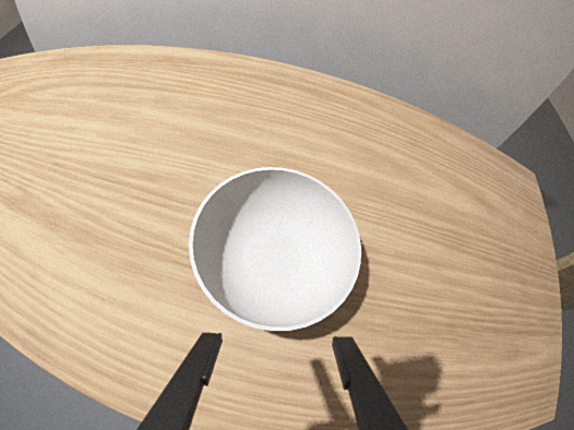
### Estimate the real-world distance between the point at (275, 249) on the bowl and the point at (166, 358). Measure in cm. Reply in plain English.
Somewhere around 15.2 cm.

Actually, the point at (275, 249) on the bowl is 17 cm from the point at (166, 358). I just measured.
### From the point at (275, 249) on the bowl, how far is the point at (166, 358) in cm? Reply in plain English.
It's 17 cm, as stated.

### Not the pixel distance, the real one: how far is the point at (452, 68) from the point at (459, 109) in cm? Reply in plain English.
It comes to 14.4 cm.

